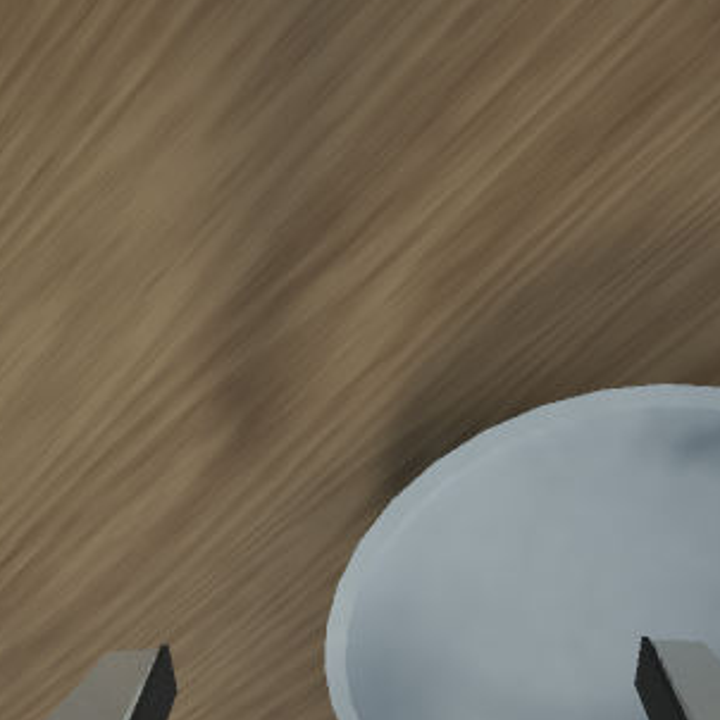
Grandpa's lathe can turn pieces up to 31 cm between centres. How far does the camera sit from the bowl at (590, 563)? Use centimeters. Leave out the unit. 11.3
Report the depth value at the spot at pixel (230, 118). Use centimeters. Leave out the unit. 9.5
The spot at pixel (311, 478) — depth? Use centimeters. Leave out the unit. 11.3
